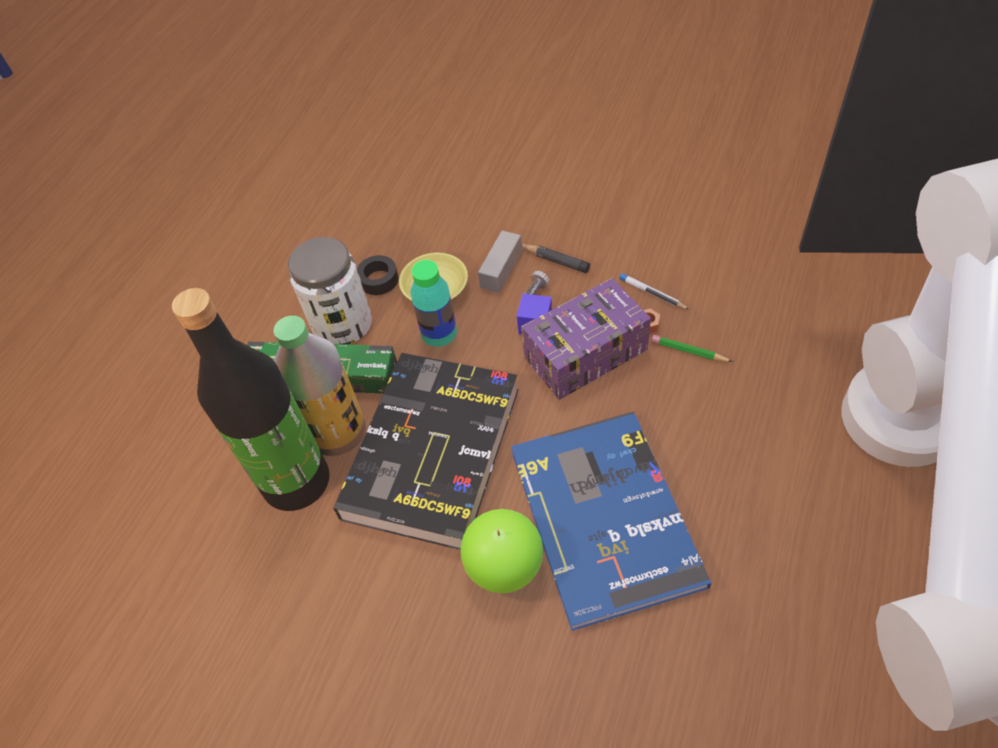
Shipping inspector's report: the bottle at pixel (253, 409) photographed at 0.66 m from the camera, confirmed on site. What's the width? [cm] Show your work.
Distance from the camera ≈ 66.0 cm (from the question)
Edge pixels: (212, 421), (281, 374)
Size in pixels = sqrt((281 - 212)^2 + (421 - 374)^2) = 83 px
Focal length ≈ 840 px
Physical size = distance from the camera * size in pixels / focal length = 66.0 * 83 / 840 = 6.5 cm
